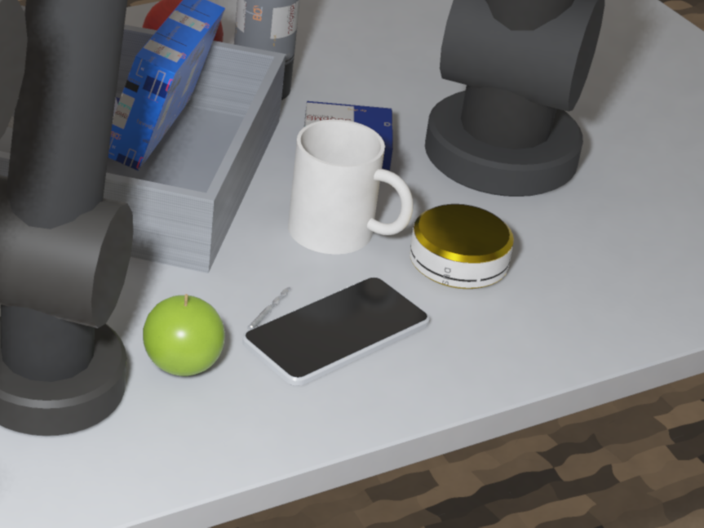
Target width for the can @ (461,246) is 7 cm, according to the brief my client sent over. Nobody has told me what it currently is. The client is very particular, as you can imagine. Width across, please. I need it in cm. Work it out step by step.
Distance: about 148.7 cm
Edge pixels: (412, 238), (511, 254)
Size in the image = sqrt((511 - 412)^2 + (254 - 238)^2) = 100 px
Focal length: about 1760 px
Physical size = distance * size in the image / focal length = 148.7 * 100 / 1760 = 8.4 cm
